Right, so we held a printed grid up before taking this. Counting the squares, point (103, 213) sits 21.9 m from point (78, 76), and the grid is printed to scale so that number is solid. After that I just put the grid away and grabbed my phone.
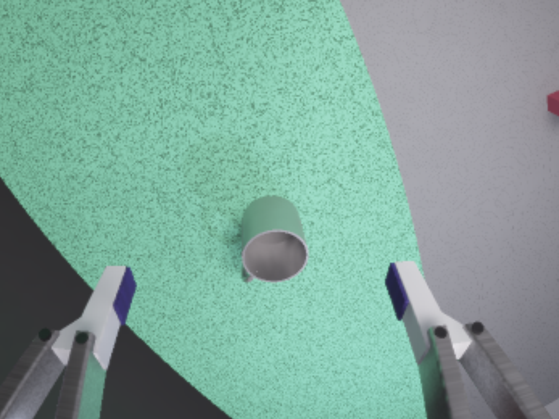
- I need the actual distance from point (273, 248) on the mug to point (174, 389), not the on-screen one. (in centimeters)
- 68.5 cm or so.
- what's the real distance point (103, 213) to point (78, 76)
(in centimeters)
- It looks closer to 21.9 cm, so I'd double-check that 21.9 m.
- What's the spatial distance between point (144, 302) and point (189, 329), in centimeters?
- Looks like 11 cm.
